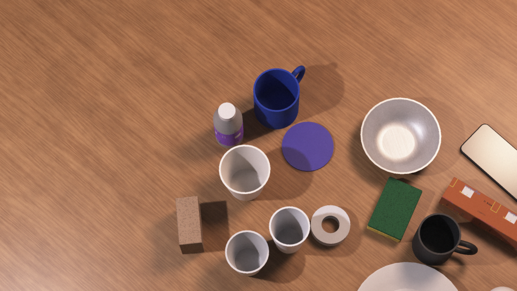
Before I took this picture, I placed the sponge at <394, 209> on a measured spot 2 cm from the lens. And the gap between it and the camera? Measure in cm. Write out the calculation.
2 cm can't be right, so I'll go by the picture.
Real size ≈ 10.3 cm
Edge pixels: (383, 235), (406, 183)
Apparent size = √((406 - 383)² + (235 - 183)²) = 57 px
Focal length ≈ 1120 px
Distance from the camera = focal length · real size / apparent size = 1120 · 10.3 / 57 = 202.4 cm
